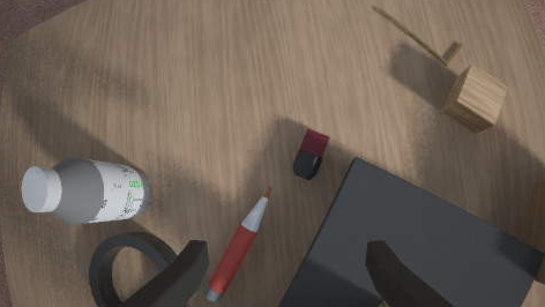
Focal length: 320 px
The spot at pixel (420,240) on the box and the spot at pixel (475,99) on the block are 11 cm apart.
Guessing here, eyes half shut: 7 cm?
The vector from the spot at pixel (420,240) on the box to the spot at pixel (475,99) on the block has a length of 11 cm.
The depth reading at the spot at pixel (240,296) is 26 cm.
